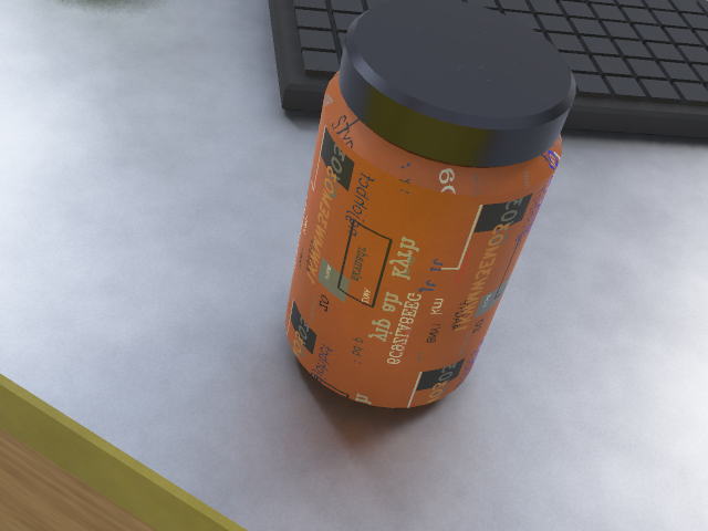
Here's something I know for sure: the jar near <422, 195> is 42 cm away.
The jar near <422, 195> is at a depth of 42 cm.
